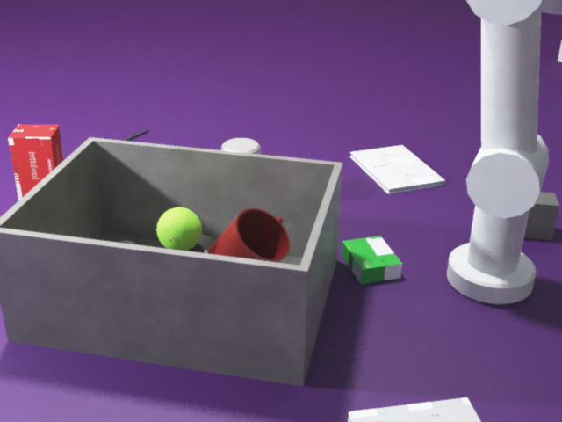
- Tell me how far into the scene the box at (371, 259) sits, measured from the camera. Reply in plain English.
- It's roughly 1.137 m from the lens.
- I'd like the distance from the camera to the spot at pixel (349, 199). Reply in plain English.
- It's 1.37 m away.
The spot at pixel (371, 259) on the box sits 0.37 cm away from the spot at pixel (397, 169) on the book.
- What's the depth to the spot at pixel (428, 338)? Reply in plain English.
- Close to 1.014 m.
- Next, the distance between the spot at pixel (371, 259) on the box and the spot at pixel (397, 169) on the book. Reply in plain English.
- Roughly 0.37 m. The 0.37 cm figure must have the wrong number or unit.
